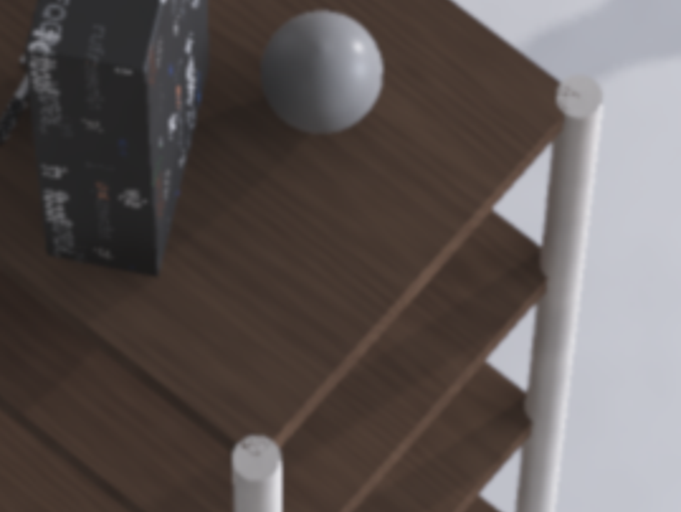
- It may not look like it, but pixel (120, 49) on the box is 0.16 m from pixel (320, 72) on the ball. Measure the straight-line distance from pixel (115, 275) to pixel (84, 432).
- about 0.16 m
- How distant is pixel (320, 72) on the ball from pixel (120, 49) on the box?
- 0.16 m
